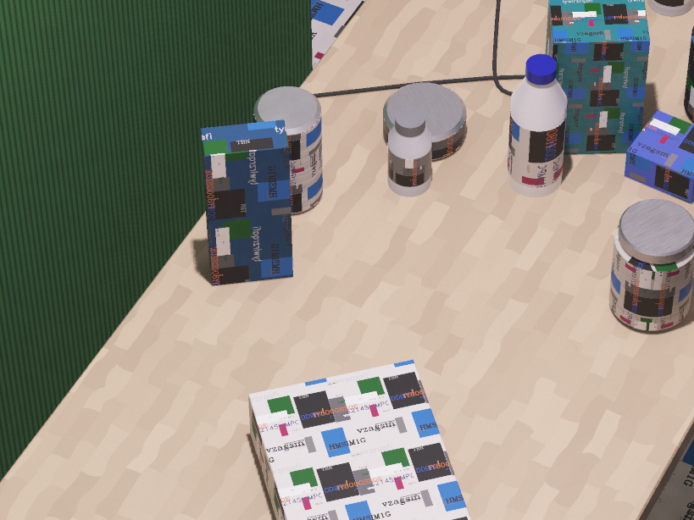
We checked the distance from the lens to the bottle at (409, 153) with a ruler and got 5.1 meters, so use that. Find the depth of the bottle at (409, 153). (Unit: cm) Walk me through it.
Distance: about 510.0 cm (as stated)
Answer: 510.0 cm
